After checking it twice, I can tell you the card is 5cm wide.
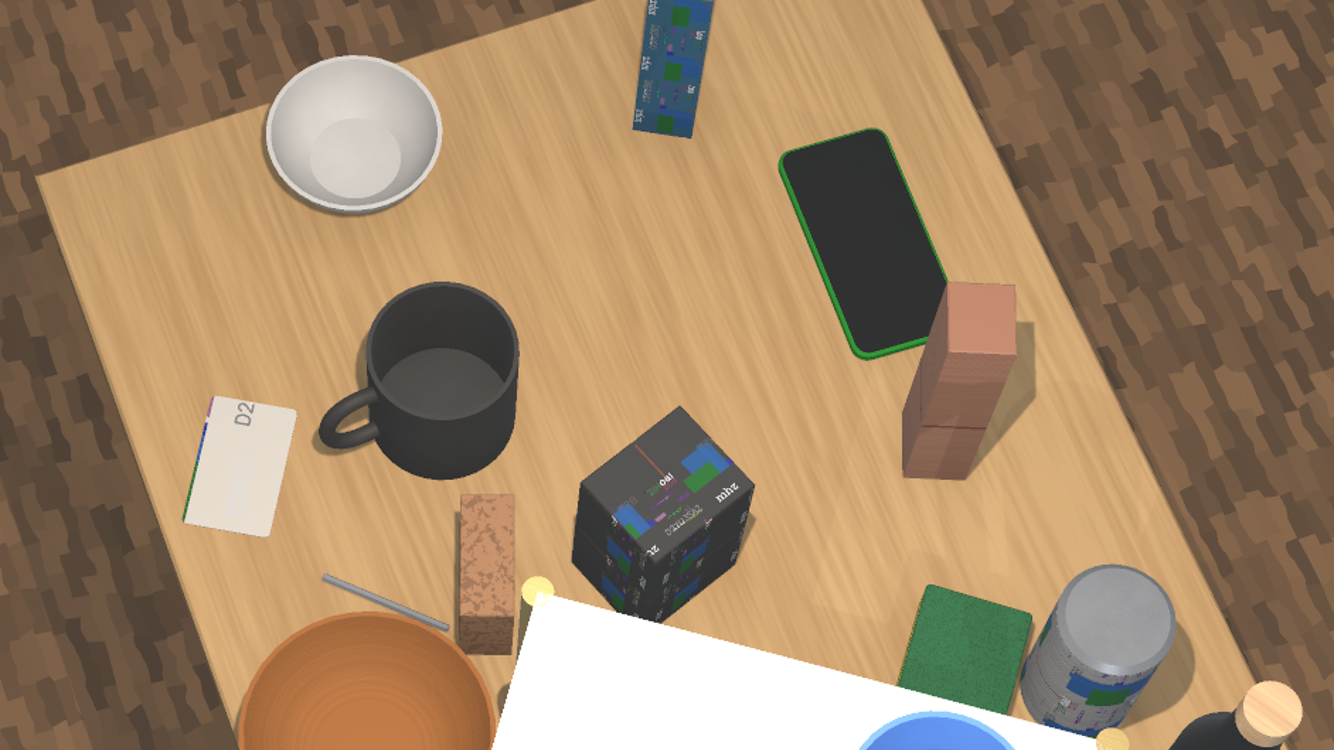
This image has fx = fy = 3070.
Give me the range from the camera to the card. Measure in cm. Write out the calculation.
Physical size = 5.0 cm (as stated)
Edges: (197, 457), (281, 476)
Size in pixels = sqrt((281 - 197)^2 + (476 - 457)^2) = 86 px
Depth = focal length * physical size / size in pixels = 3070 * 5.0 / 86 = 178.5 cm
